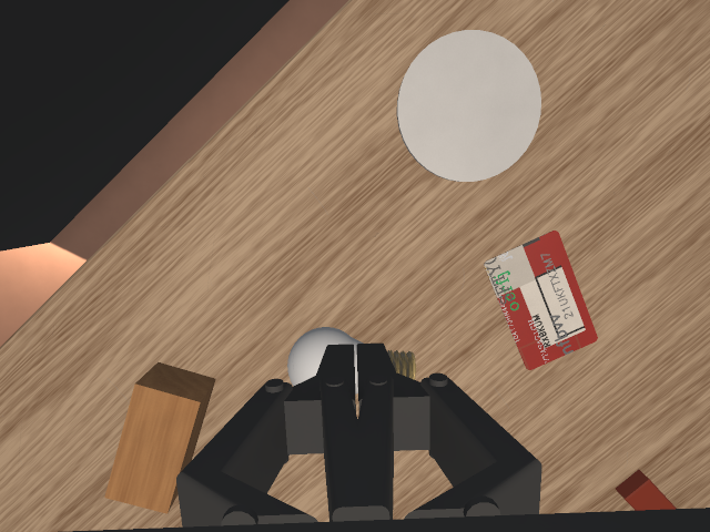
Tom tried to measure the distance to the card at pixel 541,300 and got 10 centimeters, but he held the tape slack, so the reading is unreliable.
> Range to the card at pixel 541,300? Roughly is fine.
The depth at the card at pixel 541,300 is 29 centimeters.
